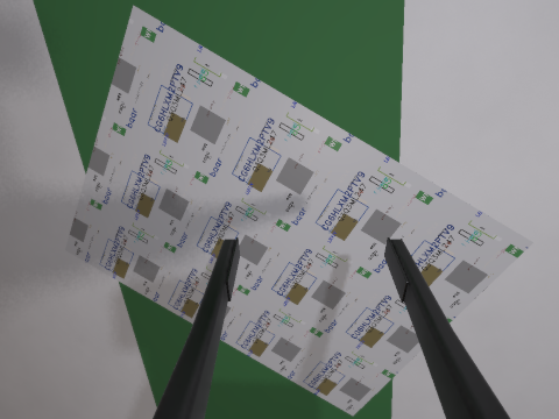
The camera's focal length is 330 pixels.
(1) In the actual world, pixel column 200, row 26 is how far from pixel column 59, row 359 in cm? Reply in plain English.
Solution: The distance is about 35.9 cm.
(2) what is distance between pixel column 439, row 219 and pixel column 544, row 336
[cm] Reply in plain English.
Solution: ~11.9 cm
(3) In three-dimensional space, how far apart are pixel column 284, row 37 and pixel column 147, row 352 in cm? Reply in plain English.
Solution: Somewhere around 30.1 cm.
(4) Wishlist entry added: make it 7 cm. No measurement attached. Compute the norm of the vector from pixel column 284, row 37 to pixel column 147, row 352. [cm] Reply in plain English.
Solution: It's about 30.1 cm.
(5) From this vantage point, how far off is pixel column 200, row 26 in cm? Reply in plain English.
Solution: 20.7 cm, roughly.
